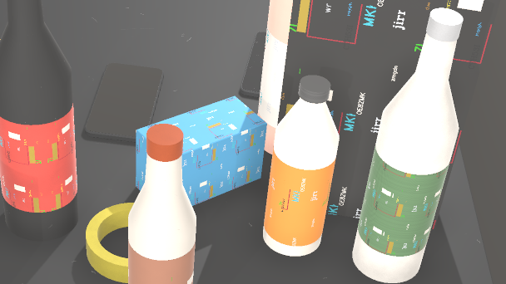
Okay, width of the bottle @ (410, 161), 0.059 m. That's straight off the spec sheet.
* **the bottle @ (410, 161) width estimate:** 0.059 m
